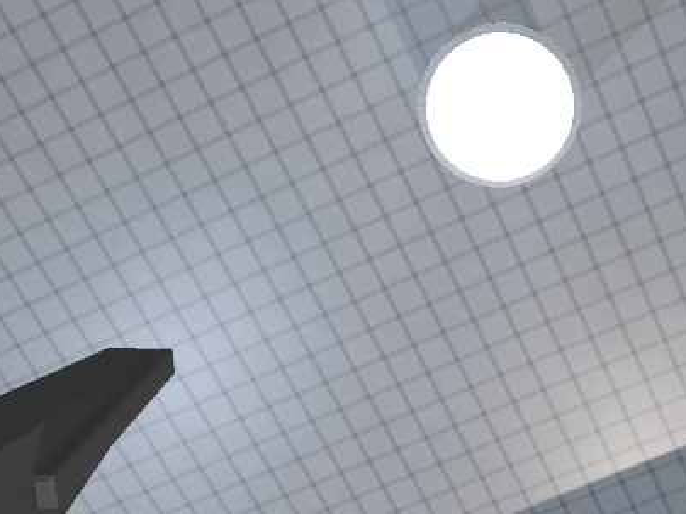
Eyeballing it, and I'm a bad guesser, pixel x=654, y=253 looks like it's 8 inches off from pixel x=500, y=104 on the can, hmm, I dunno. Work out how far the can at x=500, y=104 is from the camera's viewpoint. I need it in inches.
13 inches

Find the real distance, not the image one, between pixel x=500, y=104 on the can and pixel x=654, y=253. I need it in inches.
7 inches

